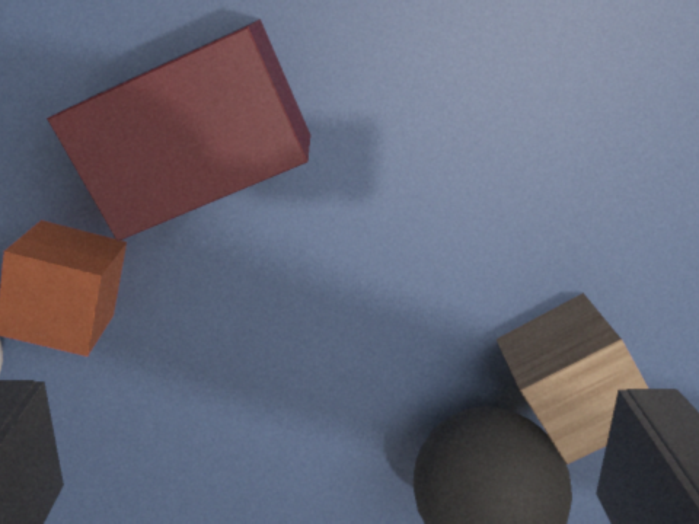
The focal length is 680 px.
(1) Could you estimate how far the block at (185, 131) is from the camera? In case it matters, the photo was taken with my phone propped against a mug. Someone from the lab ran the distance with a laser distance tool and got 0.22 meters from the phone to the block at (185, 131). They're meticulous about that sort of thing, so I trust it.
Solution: 0.22 meters
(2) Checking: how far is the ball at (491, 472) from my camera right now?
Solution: 0.265 meters
